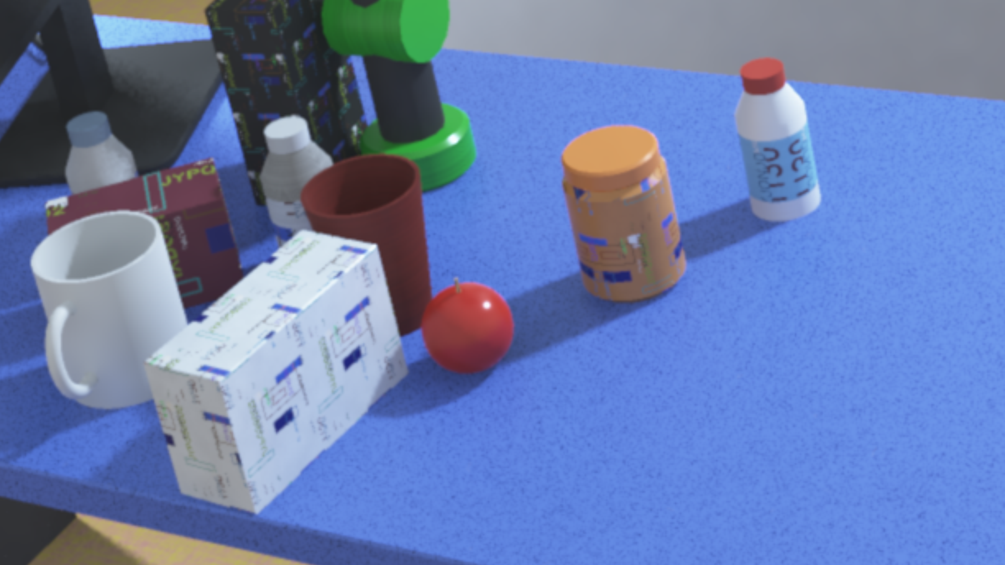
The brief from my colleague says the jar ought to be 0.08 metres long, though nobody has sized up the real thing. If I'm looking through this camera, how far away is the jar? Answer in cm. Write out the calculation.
Physical size ~ 11.8 cm
Edges: (604, 127), (639, 301)
Apparent size = sqrt((639 - 604)**2 + (301 - 127)**2) = 177 px
Focal length ~ 2810 px
Depth = focal length * physical size / apparent size = 2810 * 11.8 / 177 = 187.3 cm
